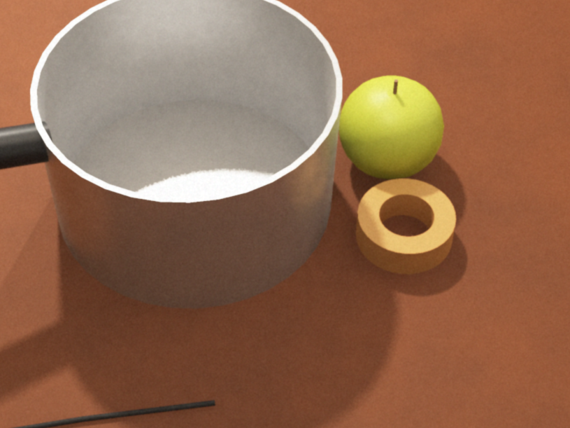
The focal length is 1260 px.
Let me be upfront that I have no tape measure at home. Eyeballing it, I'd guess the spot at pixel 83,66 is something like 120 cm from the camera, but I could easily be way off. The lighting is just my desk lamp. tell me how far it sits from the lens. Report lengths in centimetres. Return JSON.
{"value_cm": 74.6}

